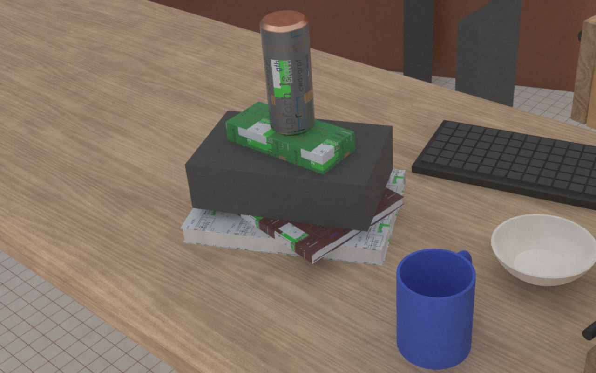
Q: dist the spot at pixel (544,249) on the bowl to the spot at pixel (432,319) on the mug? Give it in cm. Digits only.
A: 23.4
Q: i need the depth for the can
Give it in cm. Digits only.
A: 86.7
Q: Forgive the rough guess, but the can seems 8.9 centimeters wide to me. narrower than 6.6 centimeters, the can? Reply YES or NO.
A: YES
